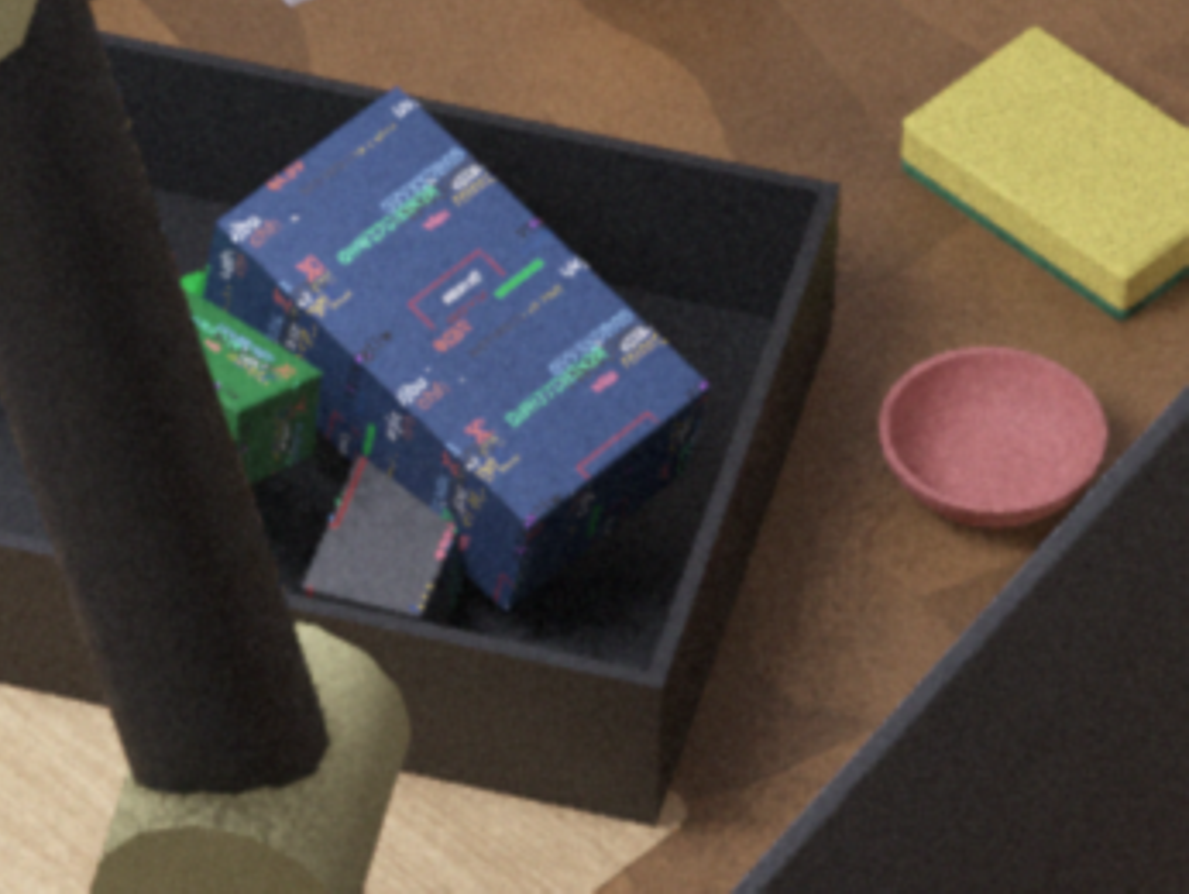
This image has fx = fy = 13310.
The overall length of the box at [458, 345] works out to 18 cm.
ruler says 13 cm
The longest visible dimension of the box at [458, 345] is 13 cm.
